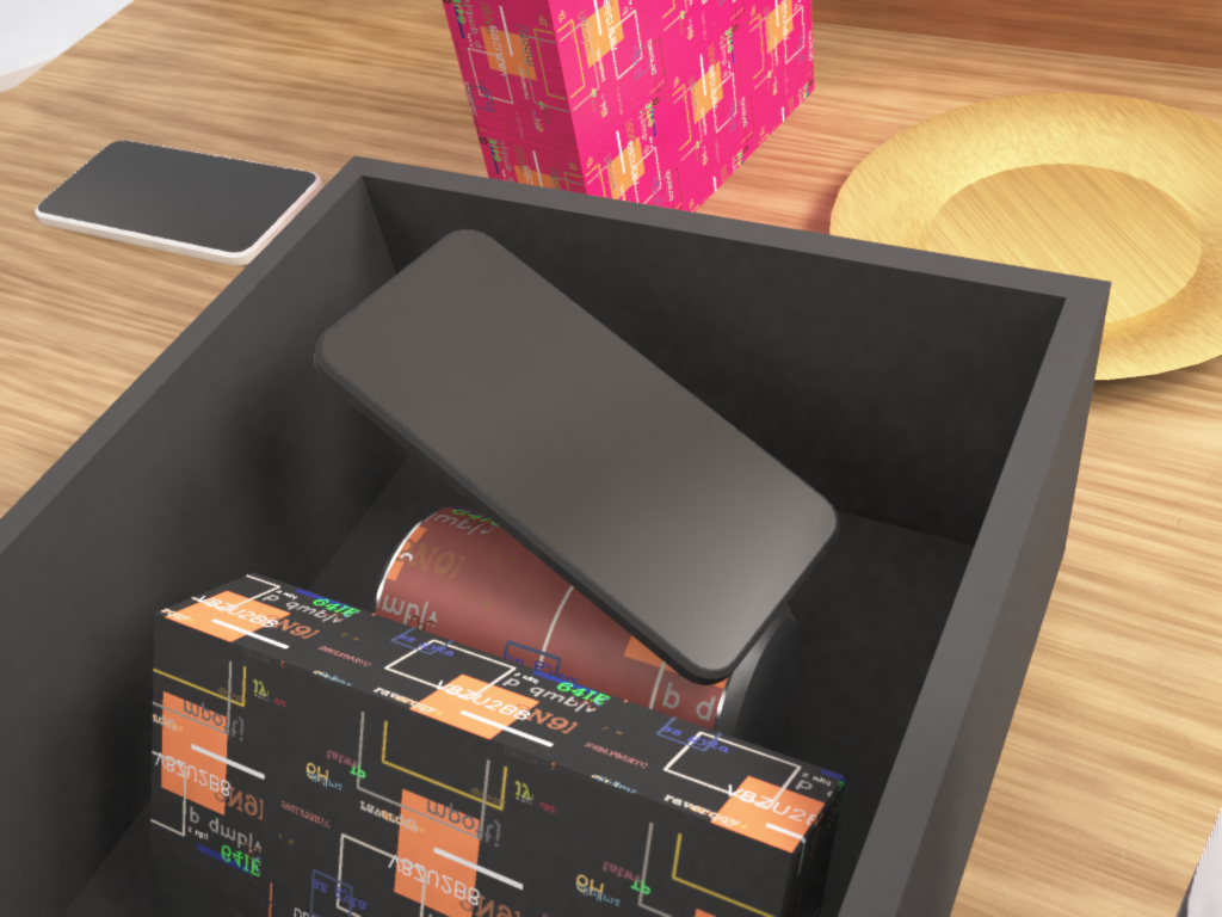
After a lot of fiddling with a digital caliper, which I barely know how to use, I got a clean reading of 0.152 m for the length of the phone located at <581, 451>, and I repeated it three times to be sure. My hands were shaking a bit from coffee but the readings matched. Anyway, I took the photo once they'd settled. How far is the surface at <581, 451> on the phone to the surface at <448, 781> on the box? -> ~0.103 m.
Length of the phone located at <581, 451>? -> 0.152 m.
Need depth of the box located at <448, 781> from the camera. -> ~0.316 m.
